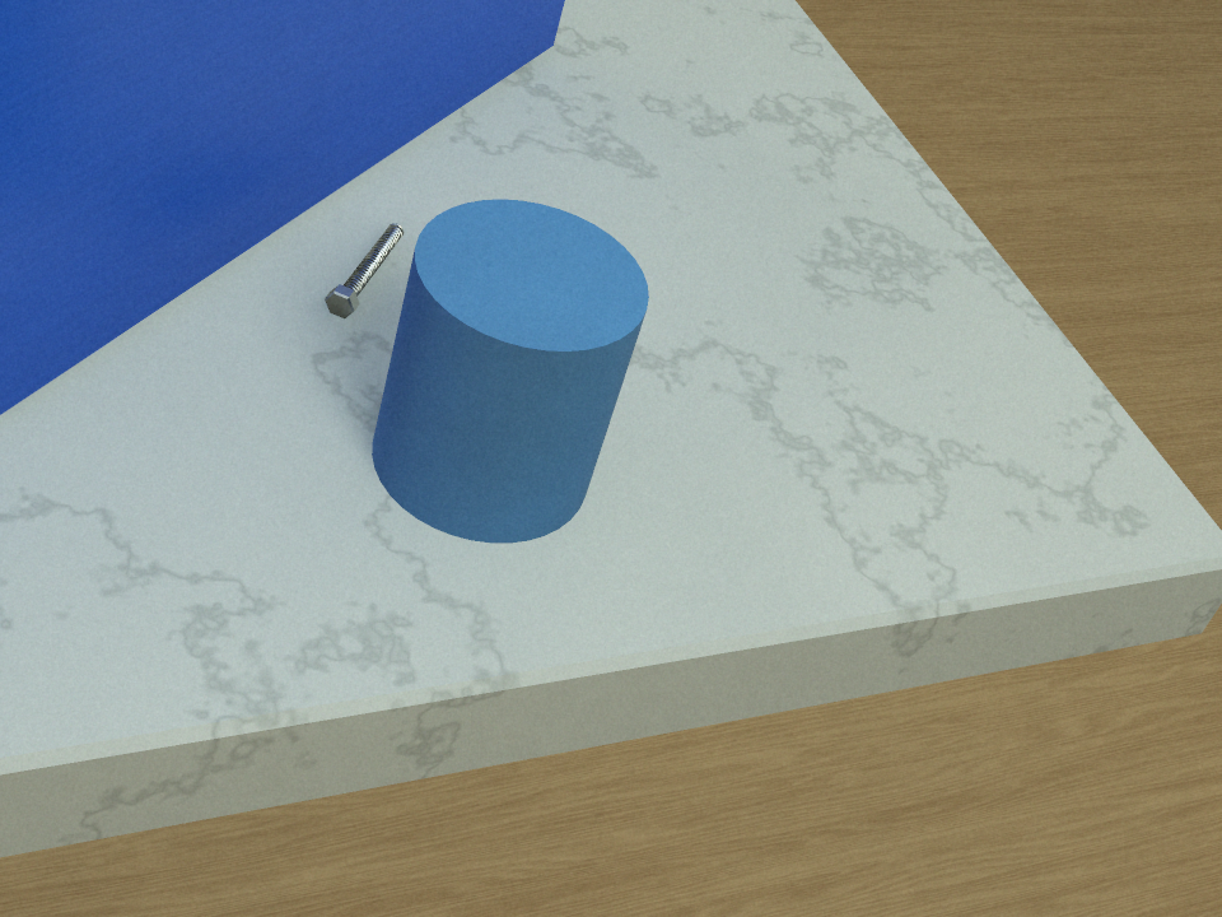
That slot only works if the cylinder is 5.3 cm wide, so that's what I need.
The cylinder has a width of 4.4 cm.
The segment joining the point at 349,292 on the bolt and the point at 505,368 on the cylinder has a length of 7.9 cm.
